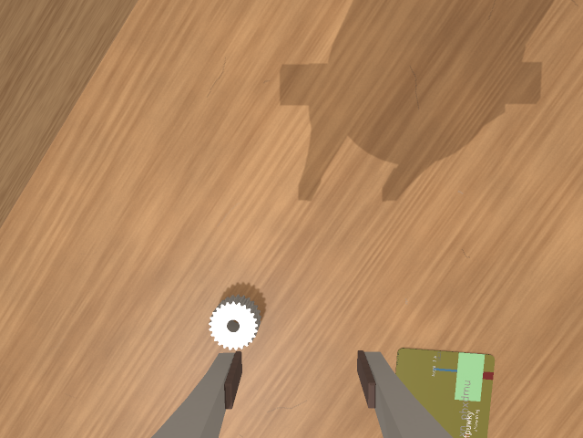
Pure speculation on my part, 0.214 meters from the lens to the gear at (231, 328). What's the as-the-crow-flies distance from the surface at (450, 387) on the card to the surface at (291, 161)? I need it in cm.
~15.5 cm
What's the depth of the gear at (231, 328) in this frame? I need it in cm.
~21.1 cm
